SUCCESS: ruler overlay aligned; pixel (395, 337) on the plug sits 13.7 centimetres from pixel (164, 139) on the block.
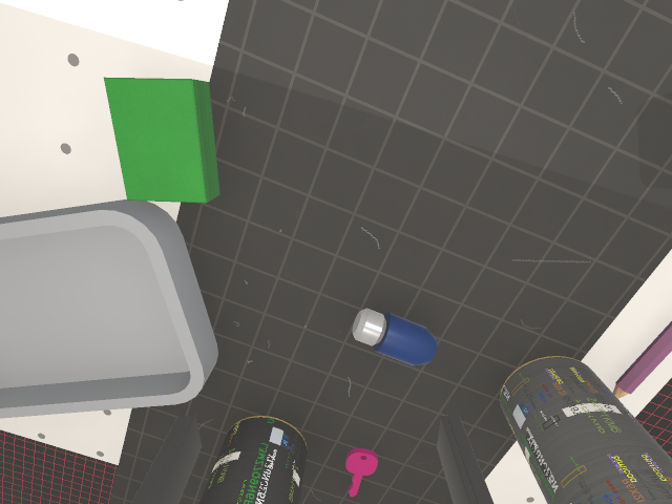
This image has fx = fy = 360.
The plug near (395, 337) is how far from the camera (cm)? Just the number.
17.9
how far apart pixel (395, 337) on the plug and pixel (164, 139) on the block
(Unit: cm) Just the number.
13.7
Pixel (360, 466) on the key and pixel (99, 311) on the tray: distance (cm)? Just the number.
18.5
